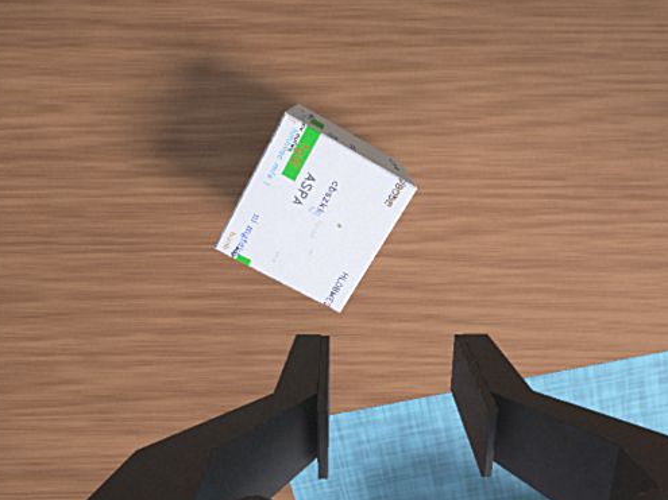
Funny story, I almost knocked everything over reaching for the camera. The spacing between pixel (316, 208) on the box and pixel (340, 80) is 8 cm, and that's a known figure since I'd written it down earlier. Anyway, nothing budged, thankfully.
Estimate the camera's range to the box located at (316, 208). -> Around 19.9 cm
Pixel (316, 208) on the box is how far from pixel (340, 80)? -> 8 cm
